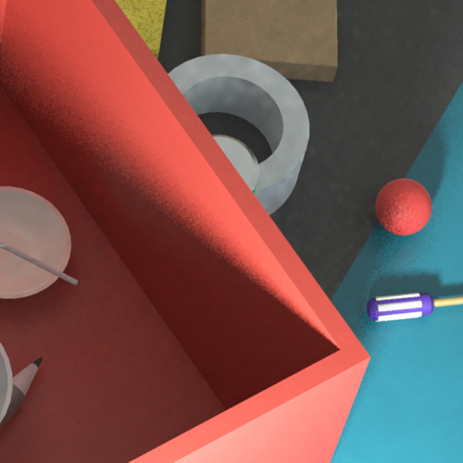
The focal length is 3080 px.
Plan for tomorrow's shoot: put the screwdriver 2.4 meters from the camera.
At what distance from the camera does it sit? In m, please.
2.13

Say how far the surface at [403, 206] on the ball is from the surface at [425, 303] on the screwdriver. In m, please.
0.07

